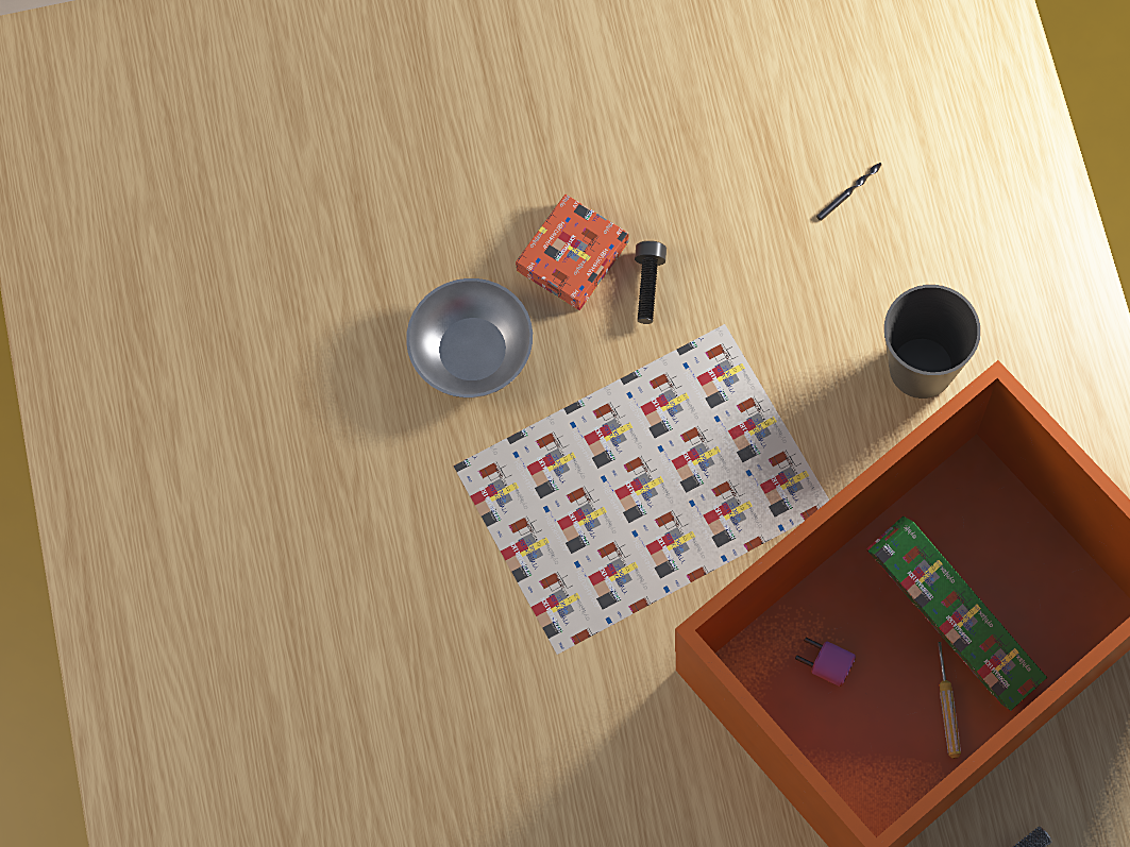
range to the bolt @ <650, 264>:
2.45 m.
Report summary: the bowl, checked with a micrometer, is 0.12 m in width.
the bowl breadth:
0.12 m.
